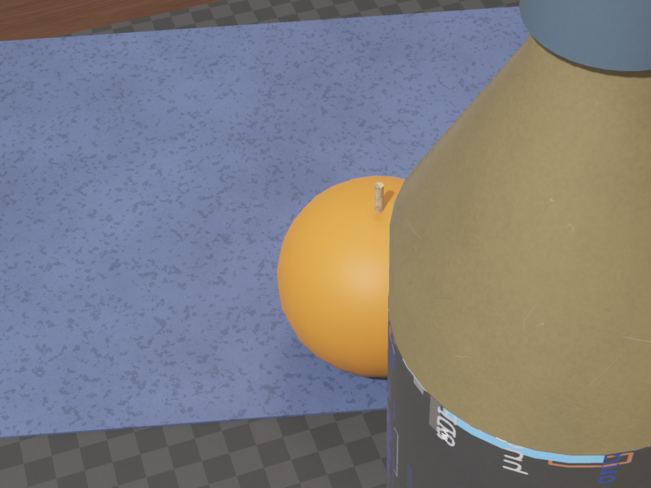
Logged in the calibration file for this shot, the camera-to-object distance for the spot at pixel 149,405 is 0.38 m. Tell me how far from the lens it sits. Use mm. 380 mm
